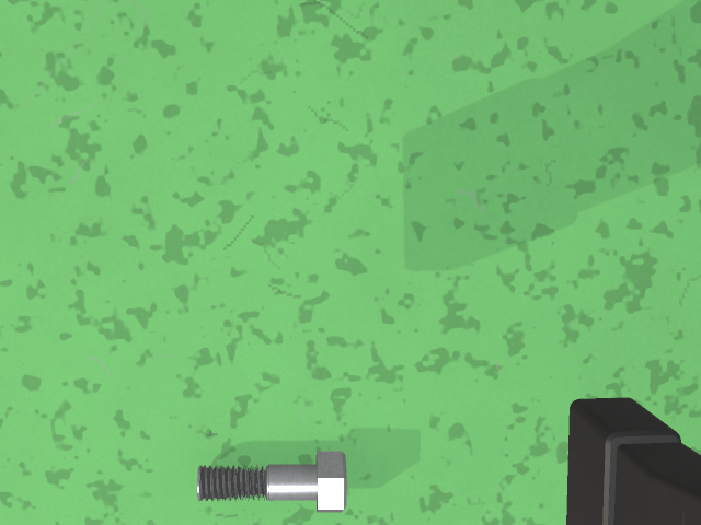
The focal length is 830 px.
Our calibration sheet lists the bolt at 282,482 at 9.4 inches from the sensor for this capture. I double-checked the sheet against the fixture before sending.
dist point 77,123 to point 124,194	0.9 inches.
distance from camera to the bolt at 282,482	9.4 inches.
